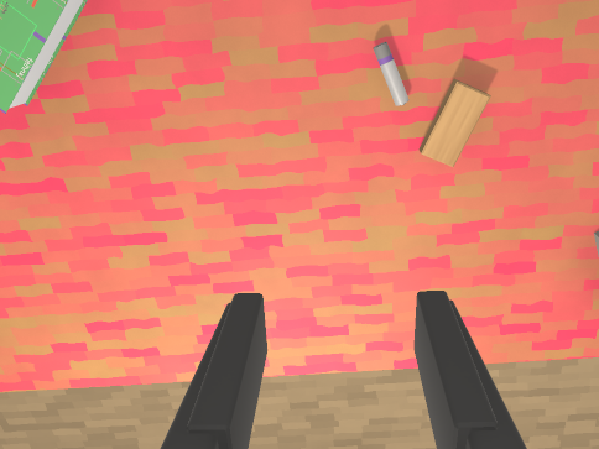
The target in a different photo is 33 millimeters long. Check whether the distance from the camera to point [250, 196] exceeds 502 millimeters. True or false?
False.
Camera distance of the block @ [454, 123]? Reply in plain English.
I'd say 366 millimeters.
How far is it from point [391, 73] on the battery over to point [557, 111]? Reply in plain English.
Around 129 millimeters.
